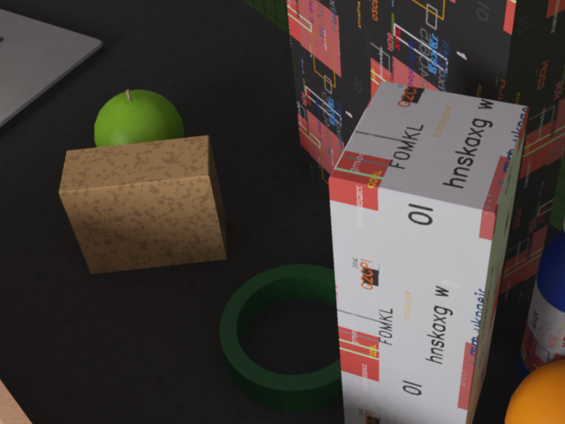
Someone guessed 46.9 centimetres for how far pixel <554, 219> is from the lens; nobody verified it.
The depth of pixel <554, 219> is 74.9 centimetres.
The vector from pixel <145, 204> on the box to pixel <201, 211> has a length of 3.8 centimetres.
